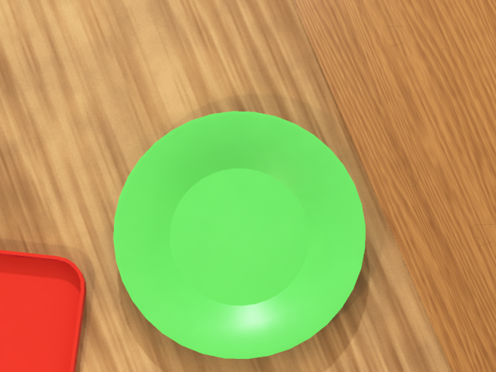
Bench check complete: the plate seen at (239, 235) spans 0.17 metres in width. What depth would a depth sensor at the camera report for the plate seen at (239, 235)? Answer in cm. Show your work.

Real size ≈ 17.0 cm (given)
Opposite edges: (113, 235), (364, 235)
Apparent size = 364 - 113 = 251 px
Focal length ≈ 1240 px
Depth = focal length * real size / apparent size = 1240 * 17.0 / 251 = 84.0 cm
